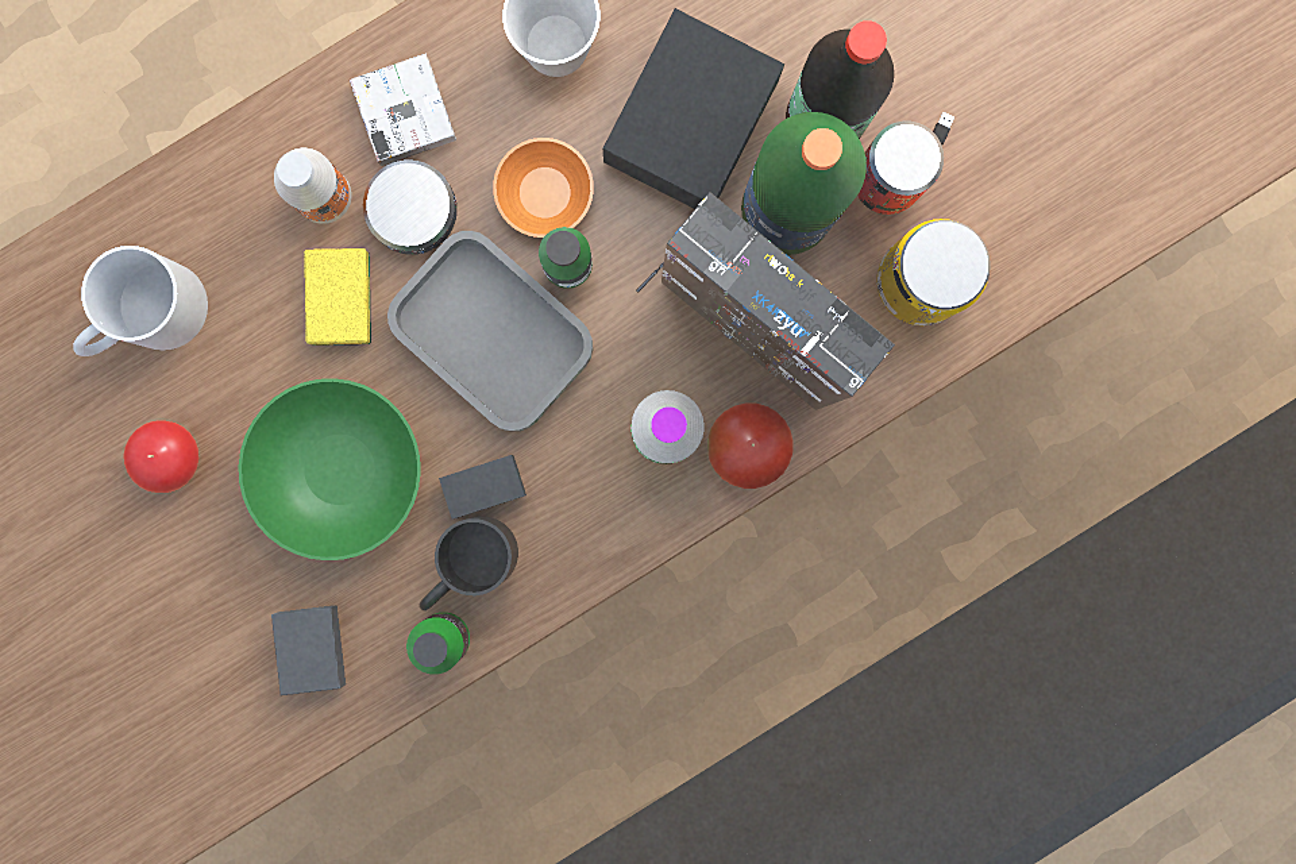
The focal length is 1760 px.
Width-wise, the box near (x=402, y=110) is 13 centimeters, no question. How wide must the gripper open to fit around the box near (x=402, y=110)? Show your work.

True span: about 13.0 cm (your figure)
No estimate is needed, so the answer is 13.0 cm.
